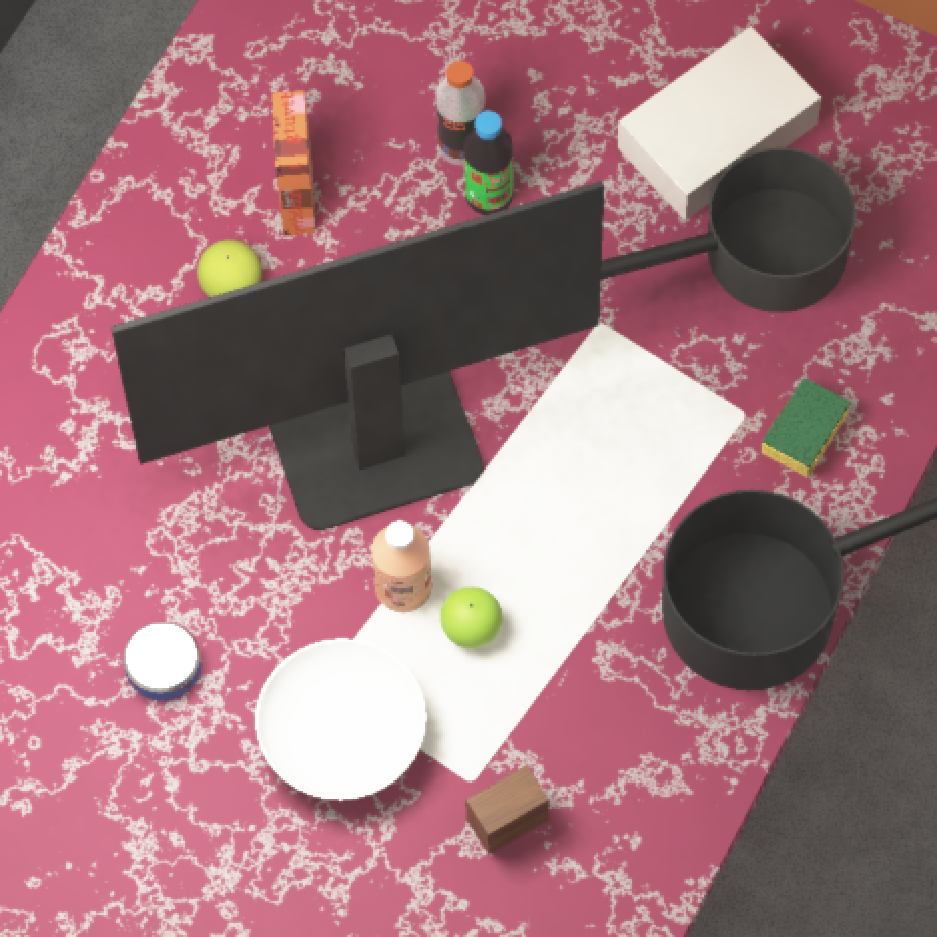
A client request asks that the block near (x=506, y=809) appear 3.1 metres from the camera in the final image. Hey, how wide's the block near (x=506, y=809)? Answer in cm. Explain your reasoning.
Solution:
Depth ~ 436.4 cm
Edges: (474, 828), (540, 790)
Apparent span = sqrt((540 - 474)**2 + (828 - 790)**2) = 76 px
Focal length ~ 4000 px
Actual span = depth * apparent span / focal length = 436.4 * 76 / 4000 = 8.3 cm
